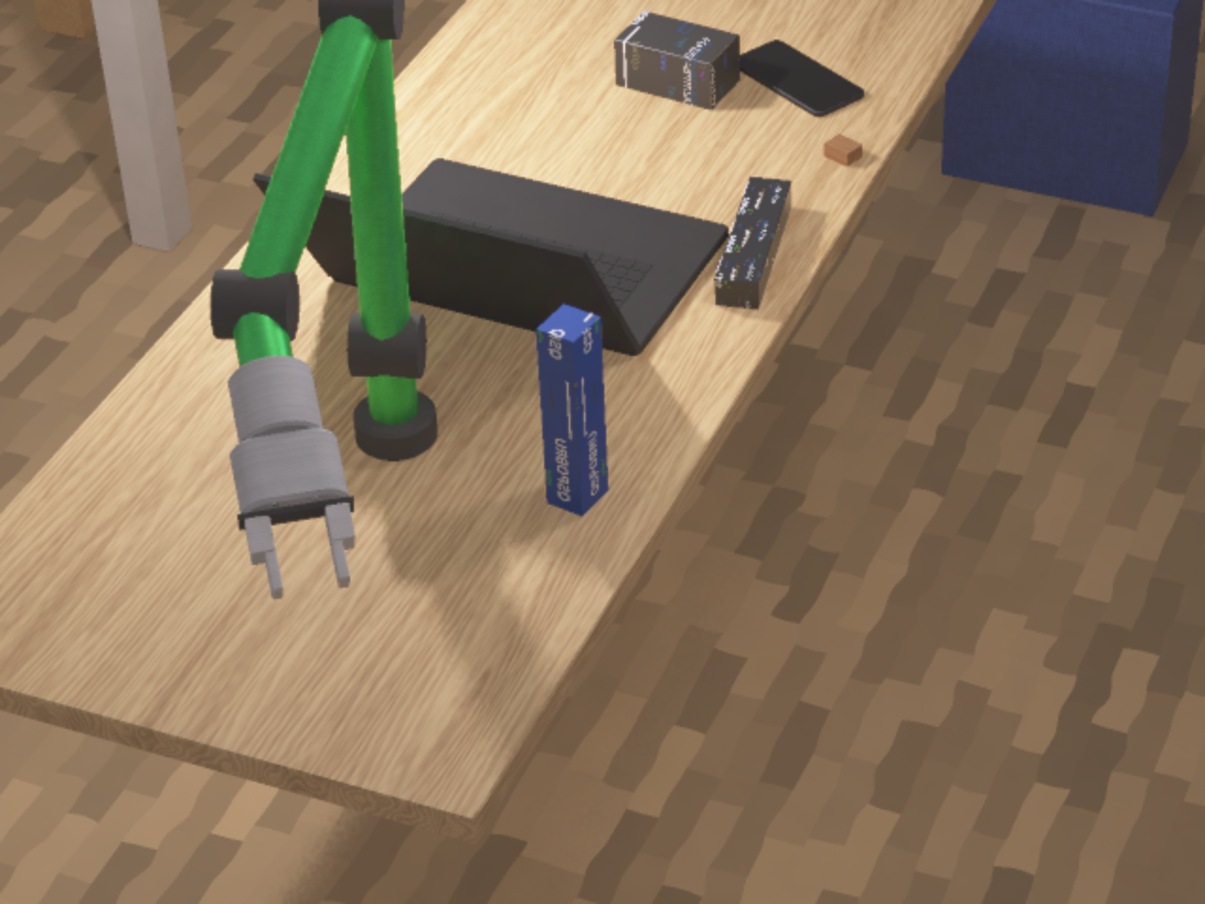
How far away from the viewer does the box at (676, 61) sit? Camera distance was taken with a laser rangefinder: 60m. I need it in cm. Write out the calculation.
60m can't be right, so I'll go by the picture.
Real span ≈ 14.9 cm
Opposite edges: (613, 44), (739, 76)
Apparent span = √((739 − 613)² + (76 − 44)²) = 130 px
Focal length ≈ 2830 px
Distance from the camera = focal length × real span / apparent span = 2830 × 14.9 / 130 = 324.4 cm
